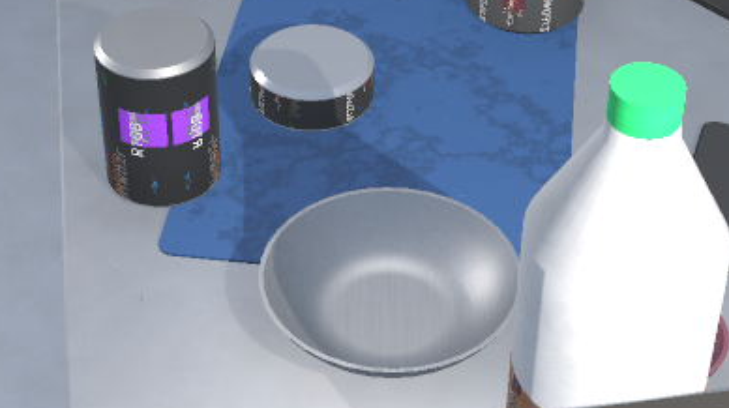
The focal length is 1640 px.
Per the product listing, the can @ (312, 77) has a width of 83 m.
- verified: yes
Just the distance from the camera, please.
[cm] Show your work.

83 m can't be right, so I'll go by the picture.
Actual span ≈ 8.3 cm
Opposite edges: (250, 78), (373, 78)
Apparent span = 373 − 250 = 123 px
Distance = focal length × actual span ÷ apparent span = 1640 × 8.3 ÷ 123 = 110.7 cm
